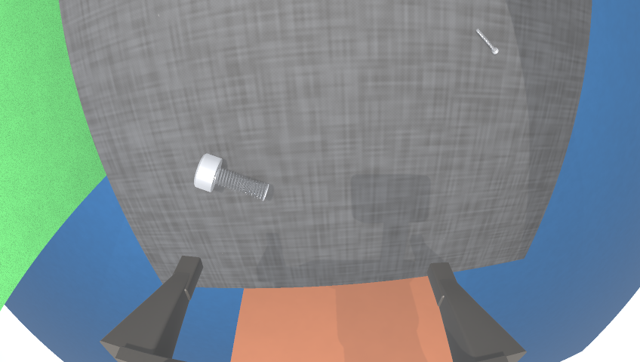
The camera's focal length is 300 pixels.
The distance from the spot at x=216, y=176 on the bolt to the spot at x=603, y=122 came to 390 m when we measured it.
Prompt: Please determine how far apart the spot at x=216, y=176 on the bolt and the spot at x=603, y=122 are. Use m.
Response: 390 m can't be right. It looks like about 1.88 m.

